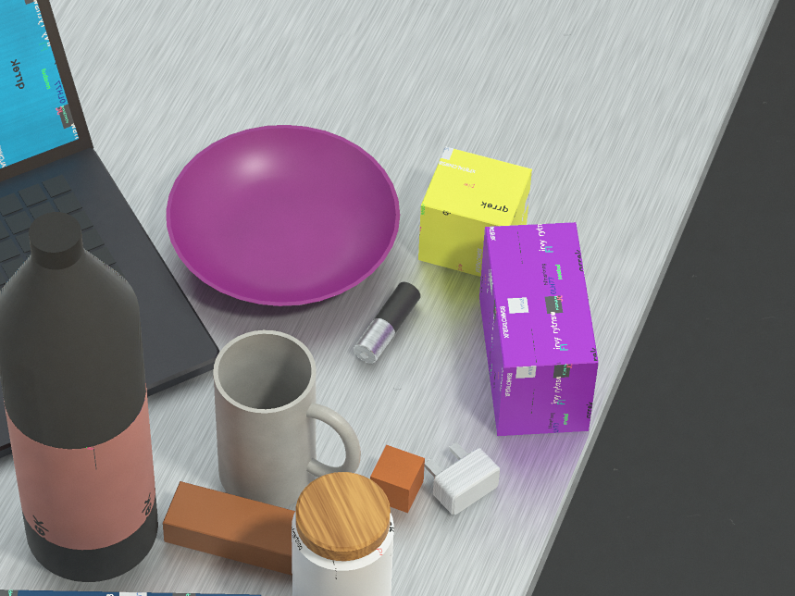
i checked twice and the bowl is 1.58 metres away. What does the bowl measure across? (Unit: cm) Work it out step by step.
Distance = 158.0 cm (your figure)
Edge pixels: (167, 215), (399, 215)
Size in the image = 399 - 167 = 232 px
Focal length ≈ 2650 px
True size = distance · size in the image / focal length = 158.0 · 232 / 2650 = 13.8 cm
